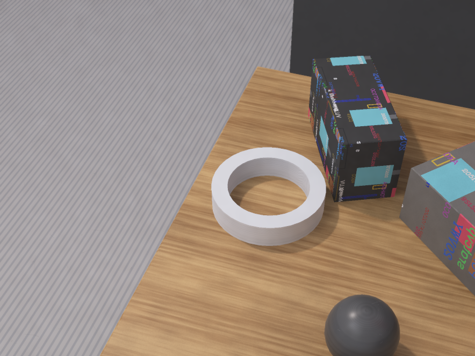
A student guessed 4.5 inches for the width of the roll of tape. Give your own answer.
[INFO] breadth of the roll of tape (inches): 4
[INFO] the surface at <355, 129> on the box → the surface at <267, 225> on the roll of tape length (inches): 4.6
